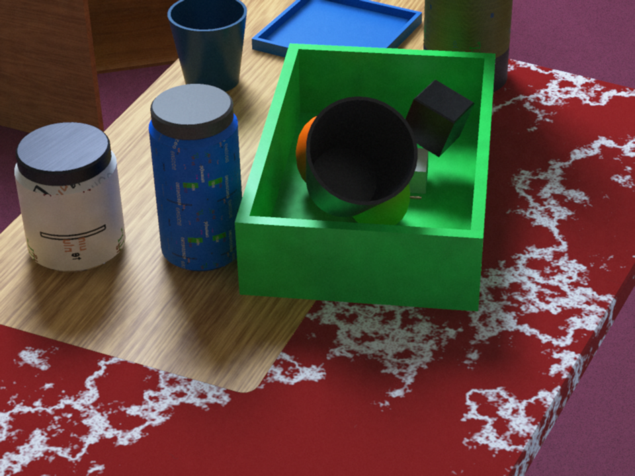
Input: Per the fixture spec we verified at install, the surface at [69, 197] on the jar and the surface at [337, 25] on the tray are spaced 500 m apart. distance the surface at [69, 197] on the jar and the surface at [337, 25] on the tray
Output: That 500 m doesn't fit this picture. I'd estimate 499 mm.
